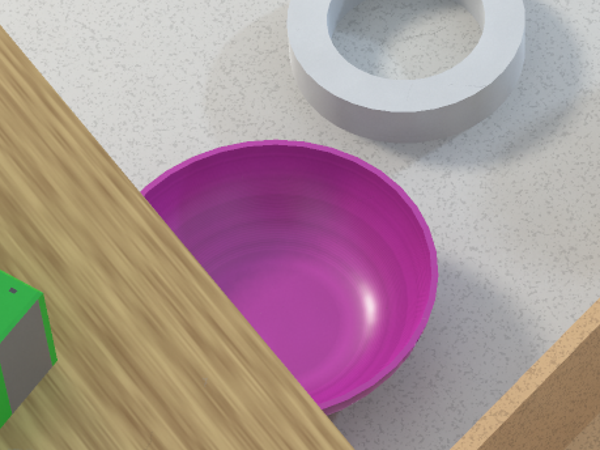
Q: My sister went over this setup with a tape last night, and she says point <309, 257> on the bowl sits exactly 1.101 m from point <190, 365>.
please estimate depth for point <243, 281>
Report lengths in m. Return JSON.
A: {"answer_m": 2.055}
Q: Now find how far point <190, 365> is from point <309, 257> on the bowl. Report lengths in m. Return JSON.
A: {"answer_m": 1.101}
